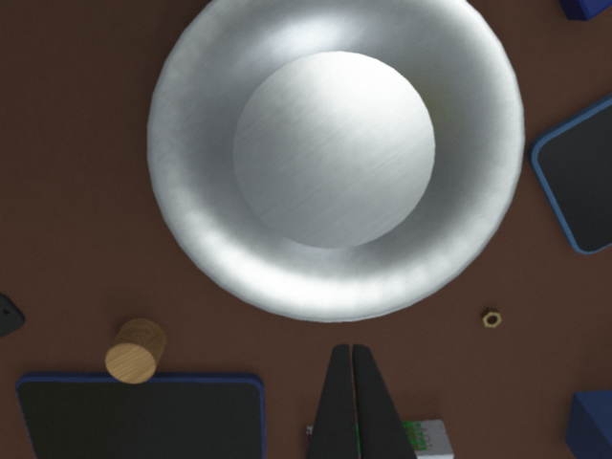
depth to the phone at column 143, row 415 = 303 mm.
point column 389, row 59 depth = 222 mm.
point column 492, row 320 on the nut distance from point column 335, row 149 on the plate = 137 mm.
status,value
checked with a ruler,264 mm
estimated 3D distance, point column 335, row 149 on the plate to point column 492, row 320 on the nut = 264 mm.
